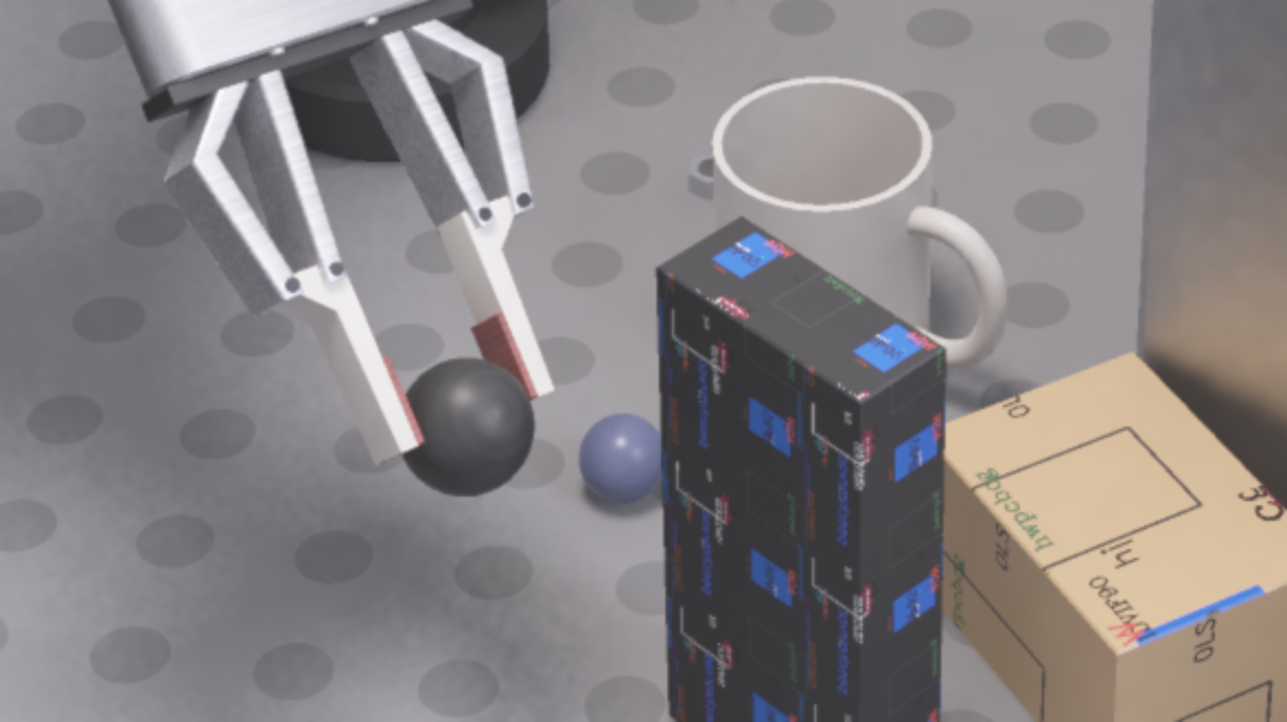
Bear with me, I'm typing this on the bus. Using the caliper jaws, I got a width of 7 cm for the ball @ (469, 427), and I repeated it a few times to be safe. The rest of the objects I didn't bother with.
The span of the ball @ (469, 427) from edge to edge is 7 cm.
